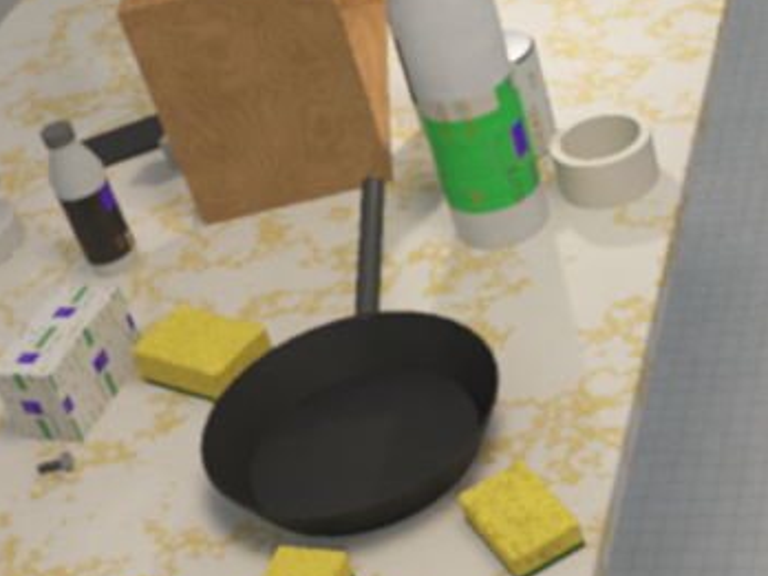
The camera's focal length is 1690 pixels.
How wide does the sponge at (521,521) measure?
~60 millimetres

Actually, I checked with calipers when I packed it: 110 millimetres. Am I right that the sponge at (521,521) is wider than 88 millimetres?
Yes

